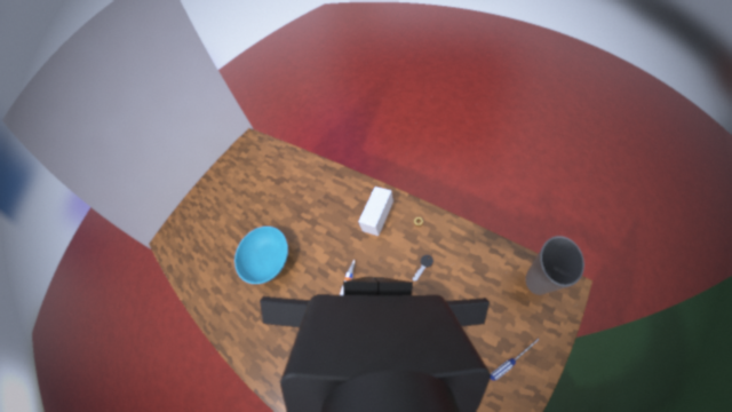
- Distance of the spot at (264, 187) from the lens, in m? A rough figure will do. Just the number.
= 0.64
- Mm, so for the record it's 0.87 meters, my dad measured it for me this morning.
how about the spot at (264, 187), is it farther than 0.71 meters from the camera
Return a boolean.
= True
